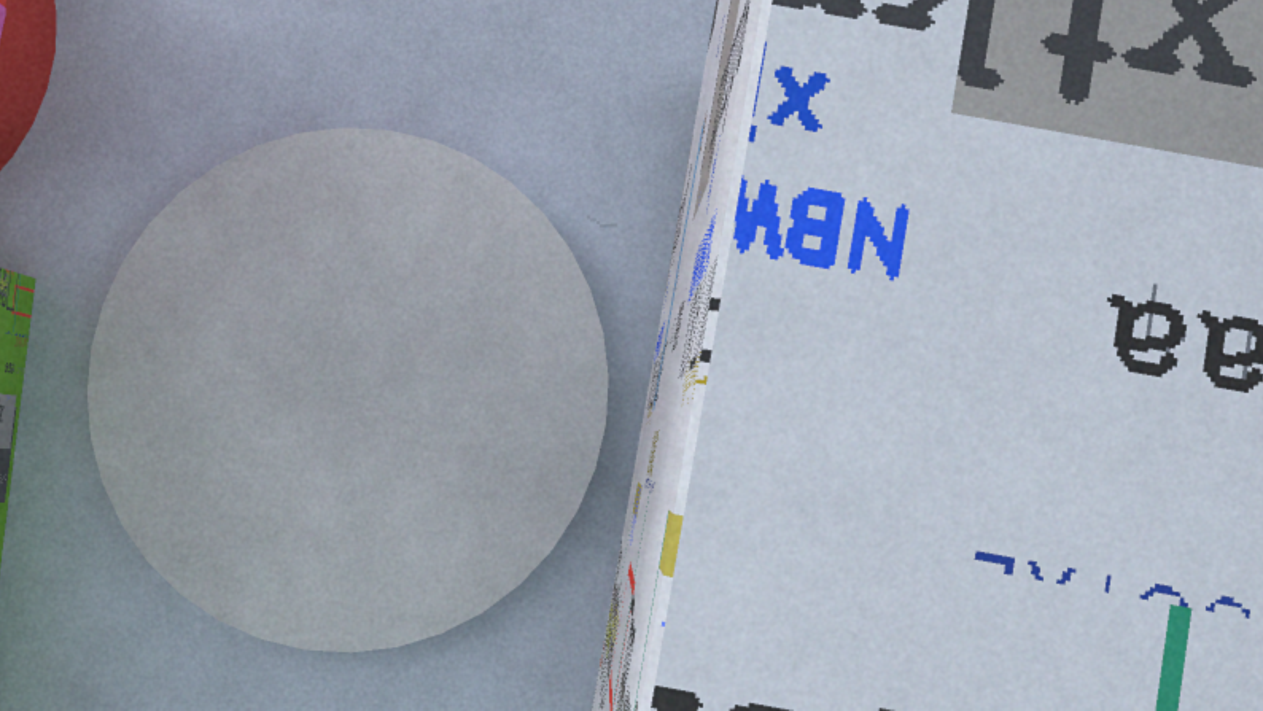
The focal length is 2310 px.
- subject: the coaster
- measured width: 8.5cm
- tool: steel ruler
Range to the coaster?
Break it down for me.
Actual size ~ 8.5 cm, as given
Edges: (113, 507), (581, 273)
Size in the image = sqrt((581 - 113)**2 + (507 - 273)**2) = 523 px
Distance from the camera = focal length * actual size / size in the image = 2310 * 8.5 / 523 = 37.5 cm
